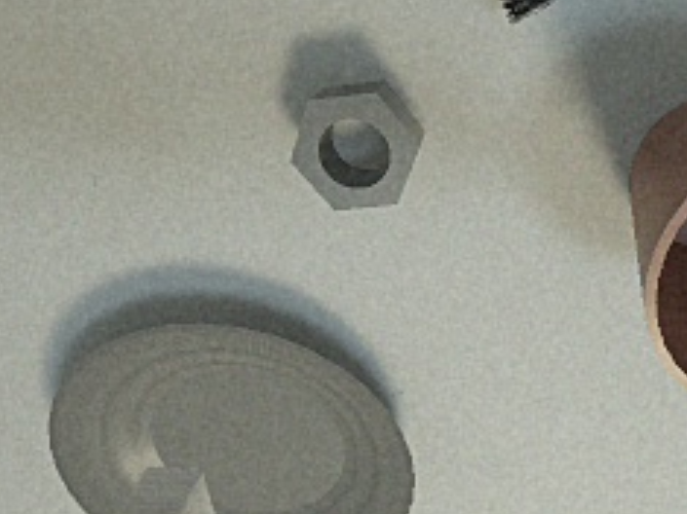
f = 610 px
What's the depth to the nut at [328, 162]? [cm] 22.1 centimeters
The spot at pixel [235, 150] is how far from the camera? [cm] 24.1 centimeters
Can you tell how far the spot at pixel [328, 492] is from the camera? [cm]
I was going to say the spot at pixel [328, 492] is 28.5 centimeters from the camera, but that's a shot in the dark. 30.9 centimeters
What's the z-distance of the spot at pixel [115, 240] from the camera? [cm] 27 centimeters
